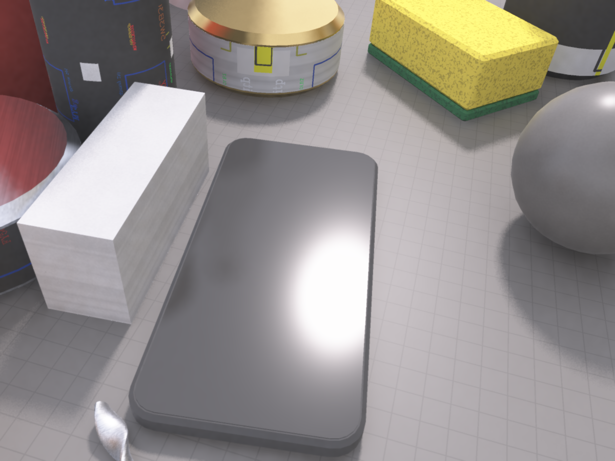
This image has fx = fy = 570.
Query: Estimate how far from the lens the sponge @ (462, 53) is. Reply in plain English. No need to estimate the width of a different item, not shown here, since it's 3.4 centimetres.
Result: 28.5 centimetres.
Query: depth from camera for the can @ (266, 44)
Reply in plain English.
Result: Maybe 28 centimetres.
